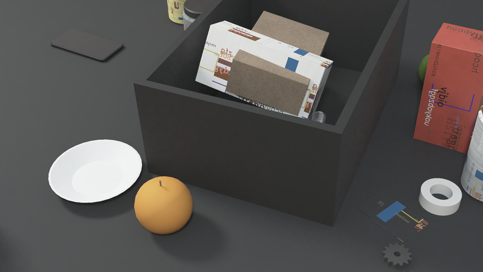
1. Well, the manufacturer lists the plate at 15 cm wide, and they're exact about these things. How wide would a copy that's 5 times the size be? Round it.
75 cm
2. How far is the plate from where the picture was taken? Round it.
105 cm
